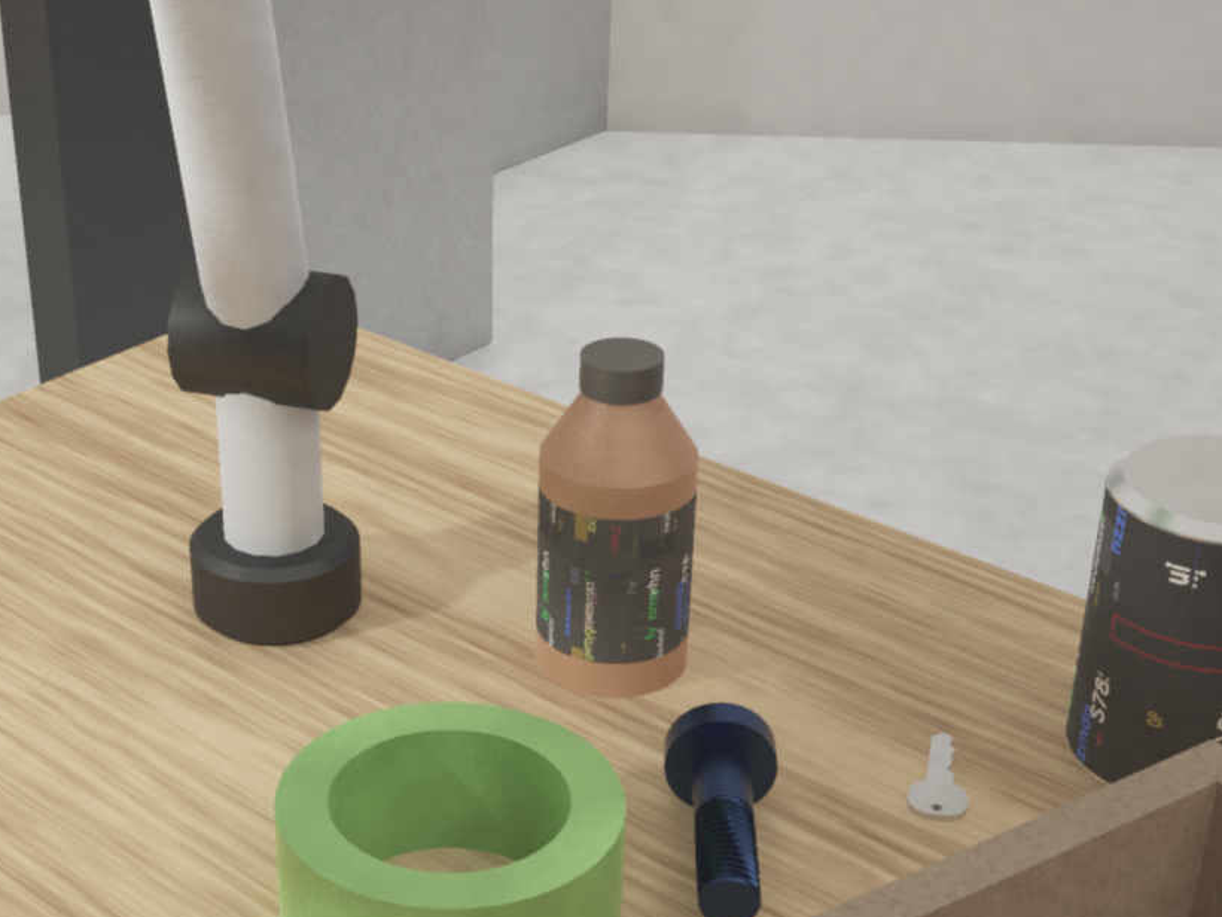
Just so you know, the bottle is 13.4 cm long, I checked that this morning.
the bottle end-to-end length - 13.4 cm
